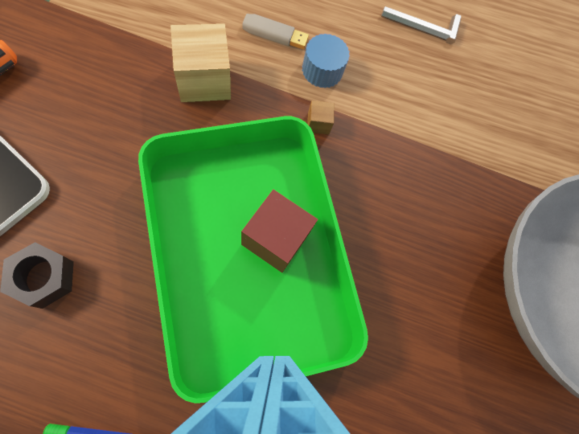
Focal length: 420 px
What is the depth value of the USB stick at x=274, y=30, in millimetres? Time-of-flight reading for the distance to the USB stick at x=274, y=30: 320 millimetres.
It's 320 millimetres, as stated.

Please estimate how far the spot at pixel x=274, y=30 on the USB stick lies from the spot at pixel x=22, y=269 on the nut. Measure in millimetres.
It comes to 239 millimetres.

